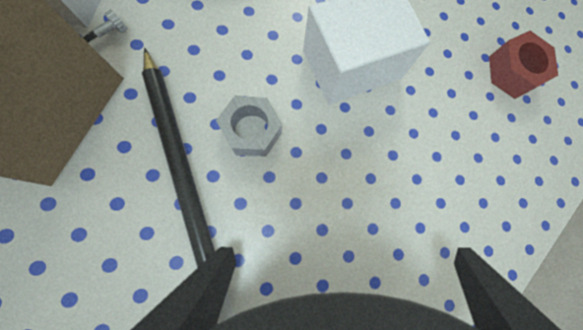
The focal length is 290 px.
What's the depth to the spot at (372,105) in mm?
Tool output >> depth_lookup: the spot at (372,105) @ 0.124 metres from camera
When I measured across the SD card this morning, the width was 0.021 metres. 124 millimeters
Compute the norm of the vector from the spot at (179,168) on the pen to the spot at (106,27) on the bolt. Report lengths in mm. 61 millimeters
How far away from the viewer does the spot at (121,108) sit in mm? 120 millimeters
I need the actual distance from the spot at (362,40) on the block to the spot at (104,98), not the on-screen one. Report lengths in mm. 94 millimeters
